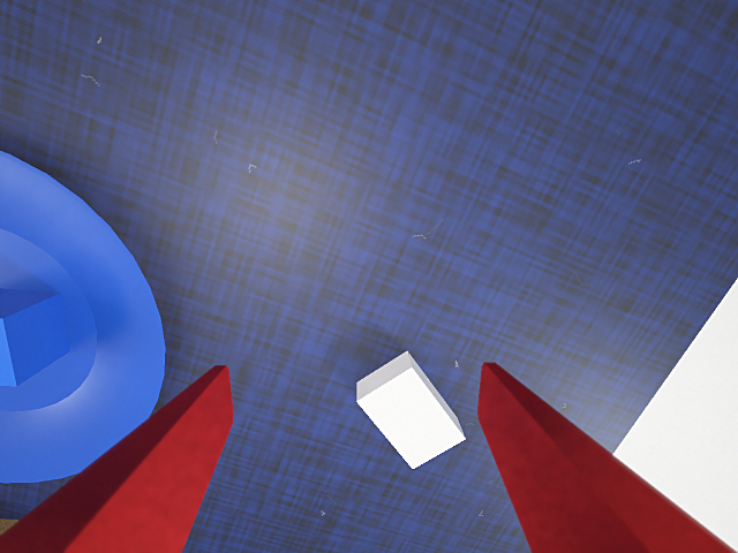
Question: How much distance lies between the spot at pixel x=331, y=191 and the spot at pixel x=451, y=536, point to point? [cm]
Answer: 26.3

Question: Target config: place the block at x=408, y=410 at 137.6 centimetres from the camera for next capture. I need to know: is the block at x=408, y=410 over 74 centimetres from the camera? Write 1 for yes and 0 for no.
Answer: 0

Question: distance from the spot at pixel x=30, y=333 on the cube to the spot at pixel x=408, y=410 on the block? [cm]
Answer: 20.5

